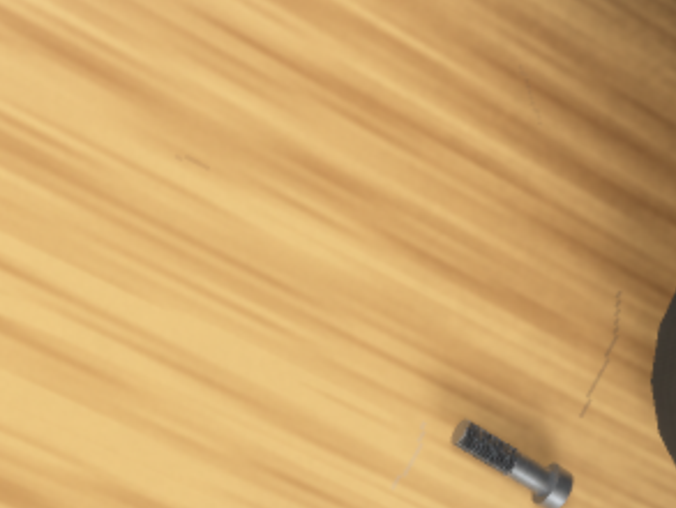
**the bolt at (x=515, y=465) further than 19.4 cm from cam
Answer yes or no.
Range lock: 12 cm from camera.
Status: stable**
No.

